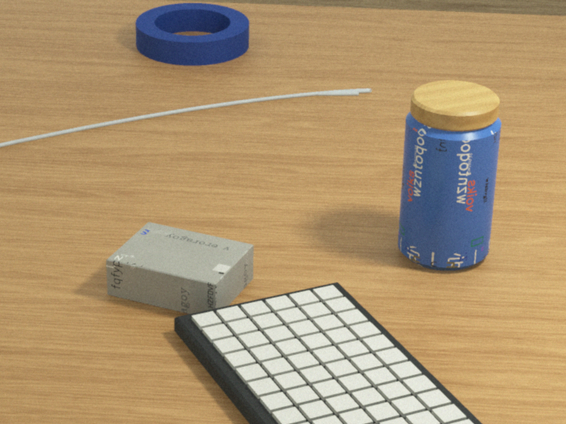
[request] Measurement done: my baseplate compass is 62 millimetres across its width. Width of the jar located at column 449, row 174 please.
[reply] 69 millimetres.
